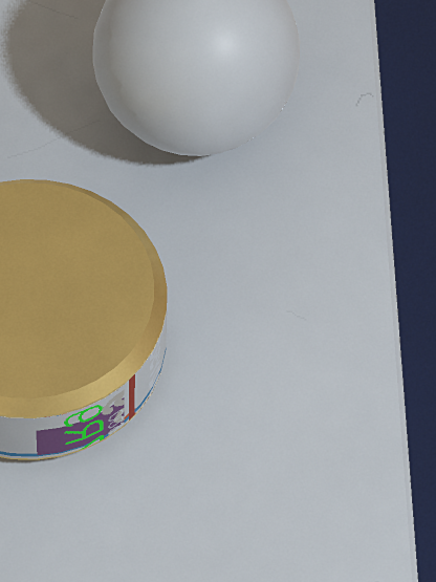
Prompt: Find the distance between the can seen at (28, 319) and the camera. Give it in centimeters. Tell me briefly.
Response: Maybe 92 cm.

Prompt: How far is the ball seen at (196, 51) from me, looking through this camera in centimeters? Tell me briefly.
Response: 94 cm.

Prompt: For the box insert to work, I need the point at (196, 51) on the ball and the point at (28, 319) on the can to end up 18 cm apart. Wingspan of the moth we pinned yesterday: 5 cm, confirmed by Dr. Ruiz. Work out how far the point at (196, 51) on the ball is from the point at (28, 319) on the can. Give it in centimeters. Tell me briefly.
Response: Approximately 10 cm.

